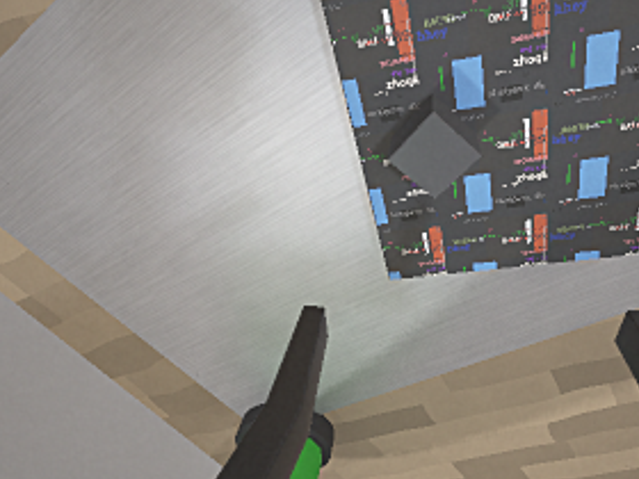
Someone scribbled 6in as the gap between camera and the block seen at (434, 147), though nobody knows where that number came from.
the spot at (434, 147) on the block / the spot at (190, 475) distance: 81in
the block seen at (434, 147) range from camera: 7in
